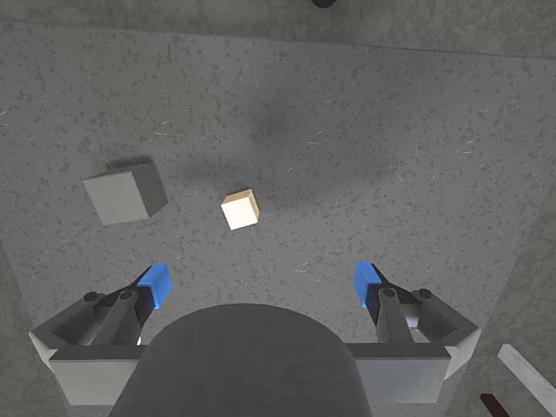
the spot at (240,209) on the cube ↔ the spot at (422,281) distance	0.24 m.
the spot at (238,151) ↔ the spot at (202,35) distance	0.1 m.
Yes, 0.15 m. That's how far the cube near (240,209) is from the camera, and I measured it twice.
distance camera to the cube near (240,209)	0.15 m.
